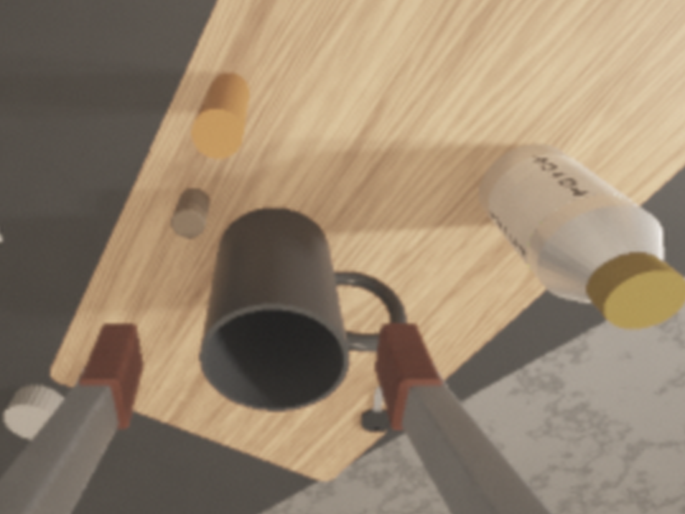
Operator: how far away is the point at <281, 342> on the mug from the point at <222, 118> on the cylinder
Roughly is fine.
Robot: 15 centimetres
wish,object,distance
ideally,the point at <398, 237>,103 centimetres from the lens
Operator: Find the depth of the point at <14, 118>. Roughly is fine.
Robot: Somewhere near 23 centimetres.
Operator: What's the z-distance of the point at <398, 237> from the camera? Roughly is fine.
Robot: 31 centimetres, roughly.
